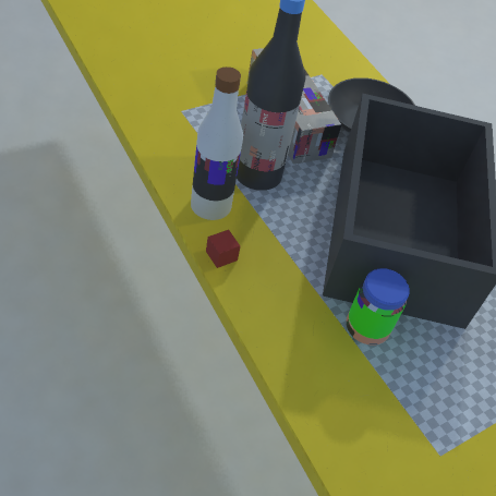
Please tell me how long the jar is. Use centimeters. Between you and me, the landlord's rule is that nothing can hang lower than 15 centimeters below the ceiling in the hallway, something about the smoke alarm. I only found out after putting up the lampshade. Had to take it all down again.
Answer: 10 centimeters or so.
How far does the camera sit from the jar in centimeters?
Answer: I'd estimate 84 centimeters.
